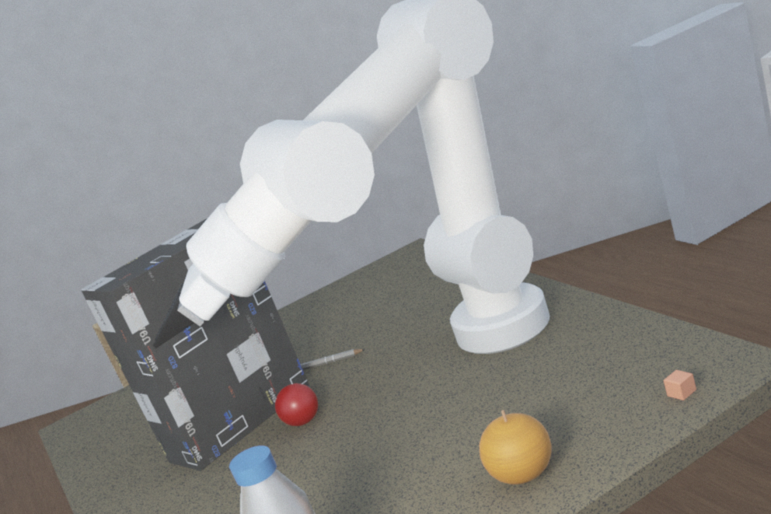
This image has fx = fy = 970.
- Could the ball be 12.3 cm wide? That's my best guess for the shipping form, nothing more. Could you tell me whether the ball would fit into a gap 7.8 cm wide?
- yes
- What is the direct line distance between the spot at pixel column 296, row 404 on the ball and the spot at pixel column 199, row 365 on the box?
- 10.9 cm
